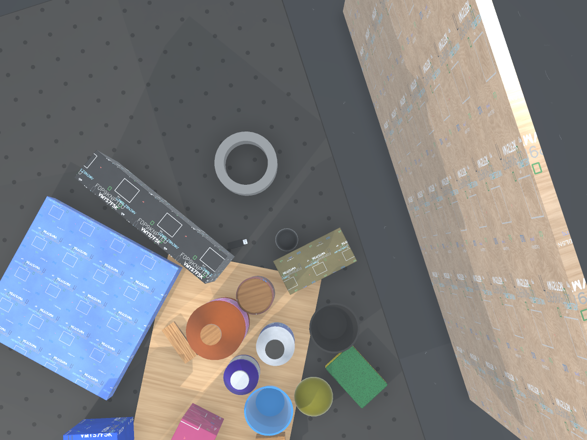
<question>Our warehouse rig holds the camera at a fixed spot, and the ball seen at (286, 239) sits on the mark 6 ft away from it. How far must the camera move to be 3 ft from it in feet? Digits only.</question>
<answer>3</answer>
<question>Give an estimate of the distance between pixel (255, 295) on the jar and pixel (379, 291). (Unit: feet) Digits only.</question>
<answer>4</answer>
